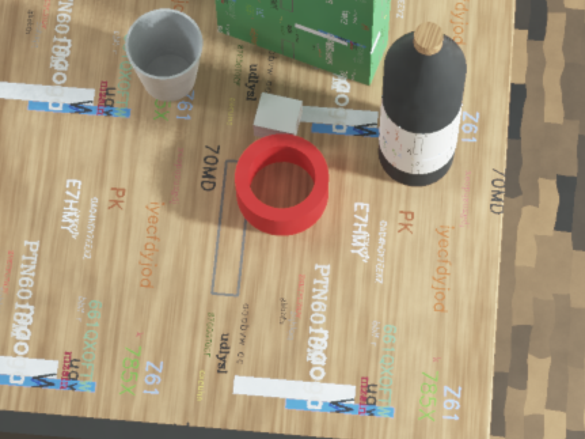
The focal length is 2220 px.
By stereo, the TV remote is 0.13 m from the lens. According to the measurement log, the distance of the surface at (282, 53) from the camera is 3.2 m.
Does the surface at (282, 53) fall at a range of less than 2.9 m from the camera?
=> no
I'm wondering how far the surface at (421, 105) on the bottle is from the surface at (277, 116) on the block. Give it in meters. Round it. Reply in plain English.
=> I get 0.3 m.
